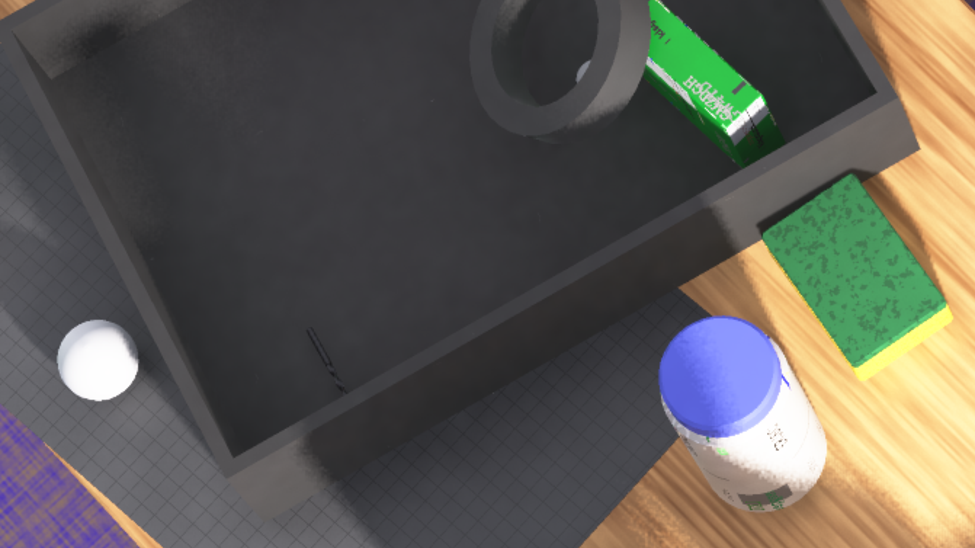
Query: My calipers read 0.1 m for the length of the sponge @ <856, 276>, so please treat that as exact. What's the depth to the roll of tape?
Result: Around 2.96 m.
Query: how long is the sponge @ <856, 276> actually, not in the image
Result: 0.1 m.
